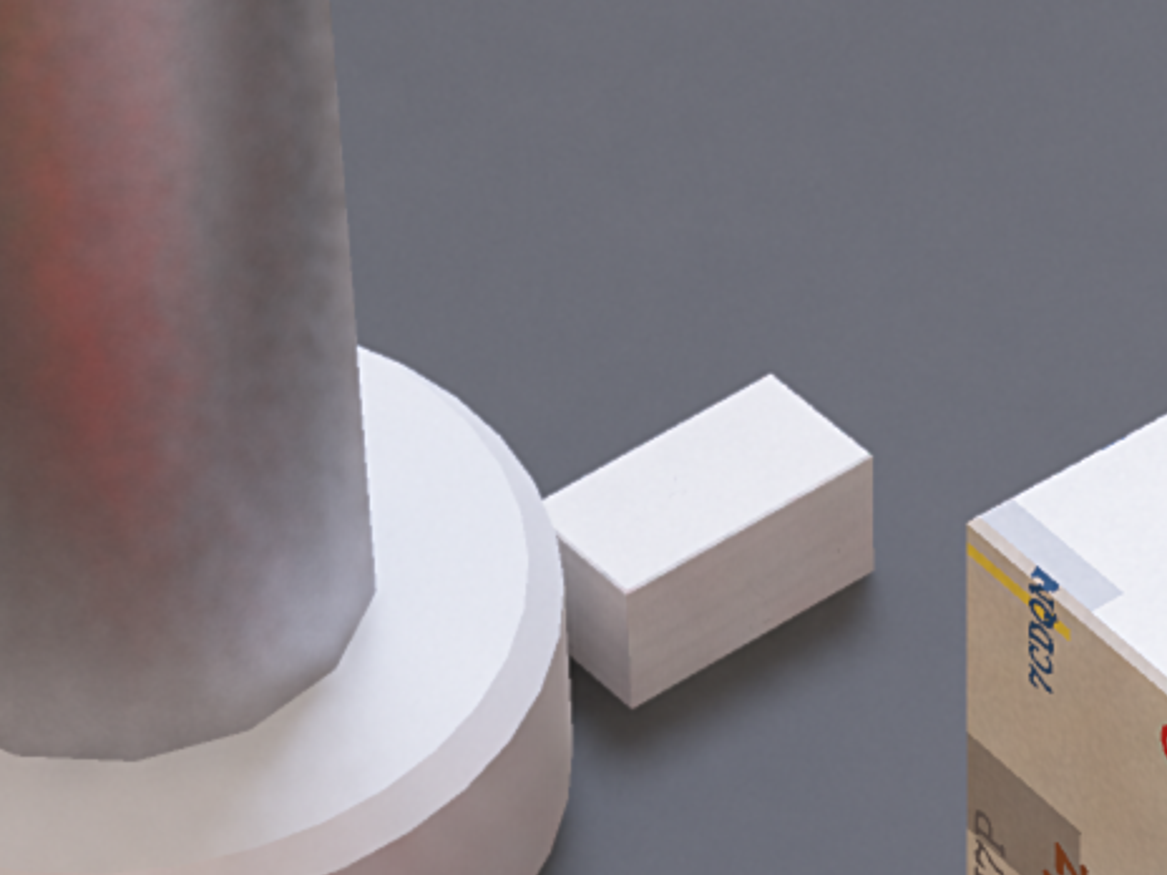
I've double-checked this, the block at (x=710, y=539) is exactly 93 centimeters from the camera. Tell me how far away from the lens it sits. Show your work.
Depth = 93.0 cm, as given
So the depth is 93.0 cm.
